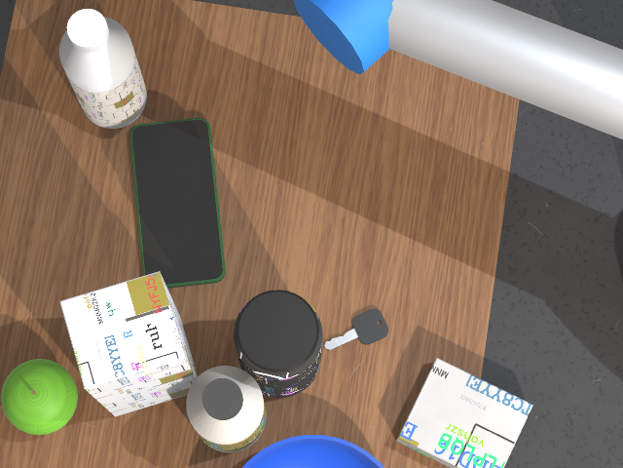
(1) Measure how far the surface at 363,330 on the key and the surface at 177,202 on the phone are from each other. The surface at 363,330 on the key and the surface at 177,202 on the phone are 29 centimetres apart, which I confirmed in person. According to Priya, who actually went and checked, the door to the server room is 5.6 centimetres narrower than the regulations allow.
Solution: 29 centimetres
